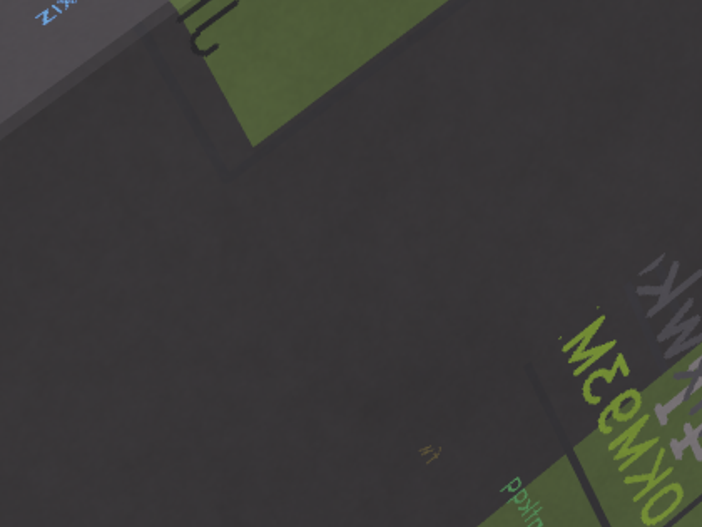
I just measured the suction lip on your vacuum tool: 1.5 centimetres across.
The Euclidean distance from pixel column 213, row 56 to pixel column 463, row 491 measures 6.4 centimetres.
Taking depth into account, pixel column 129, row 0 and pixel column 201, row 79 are 0.9 centimetres apart.
